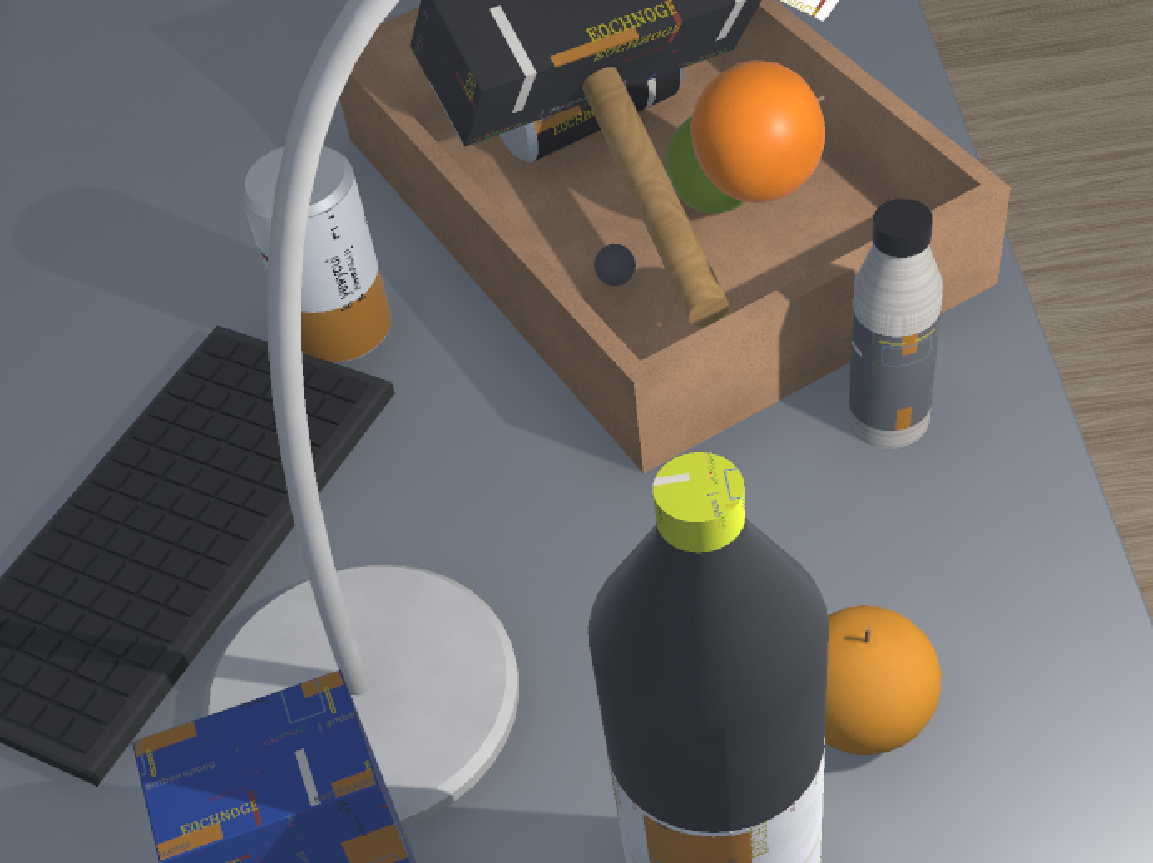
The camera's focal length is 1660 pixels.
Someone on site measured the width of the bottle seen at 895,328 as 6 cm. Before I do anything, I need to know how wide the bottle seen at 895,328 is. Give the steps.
Real span ≈ 6.0 cm (your figure)
There's nothing to calculate: the width is 6.0 cm.
